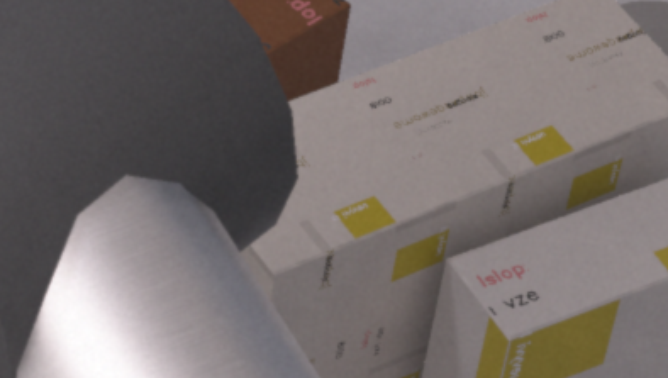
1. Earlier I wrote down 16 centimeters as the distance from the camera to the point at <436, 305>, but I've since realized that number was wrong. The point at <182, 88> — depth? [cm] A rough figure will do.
81
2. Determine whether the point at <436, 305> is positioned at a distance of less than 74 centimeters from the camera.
No
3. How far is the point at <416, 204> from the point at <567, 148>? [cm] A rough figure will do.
6
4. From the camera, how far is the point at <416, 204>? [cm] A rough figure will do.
107
